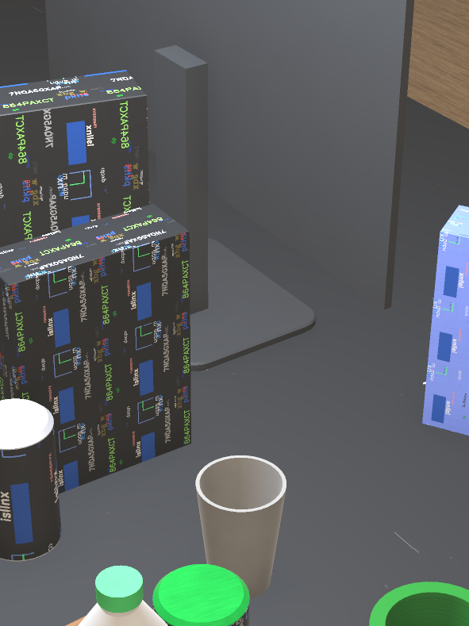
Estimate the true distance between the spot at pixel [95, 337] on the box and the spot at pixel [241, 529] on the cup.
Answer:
21.5 centimeters
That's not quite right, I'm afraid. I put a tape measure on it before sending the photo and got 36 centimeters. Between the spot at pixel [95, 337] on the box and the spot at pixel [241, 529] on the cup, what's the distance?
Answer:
36 centimeters
